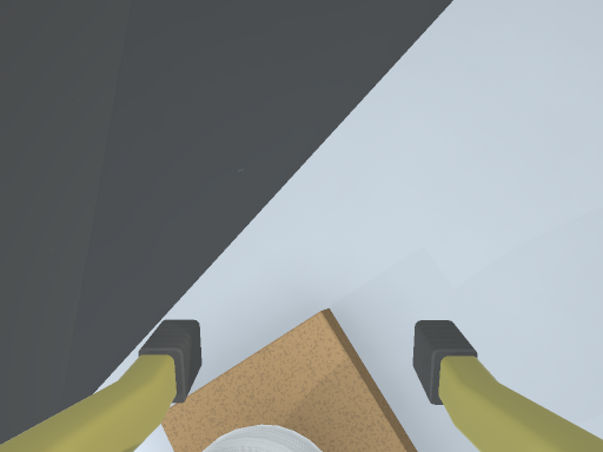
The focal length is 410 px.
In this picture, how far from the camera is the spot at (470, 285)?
It's roughly 0.199 m from the lens.
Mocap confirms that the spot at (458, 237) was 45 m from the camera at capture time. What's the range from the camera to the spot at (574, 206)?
Depth: 0.194 m.
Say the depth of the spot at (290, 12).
That's 0.243 m.
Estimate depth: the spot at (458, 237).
It looks closer to 0.204 m, so I'd double-check that 45 m.
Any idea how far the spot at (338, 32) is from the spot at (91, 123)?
The distance is about 1.394 m.
